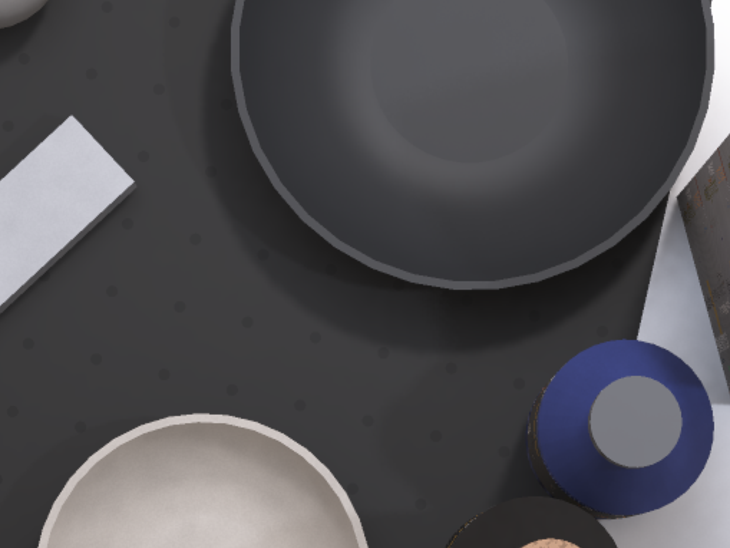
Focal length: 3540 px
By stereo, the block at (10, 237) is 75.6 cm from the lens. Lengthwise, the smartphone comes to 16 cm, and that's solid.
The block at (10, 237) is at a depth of 75.6 cm.
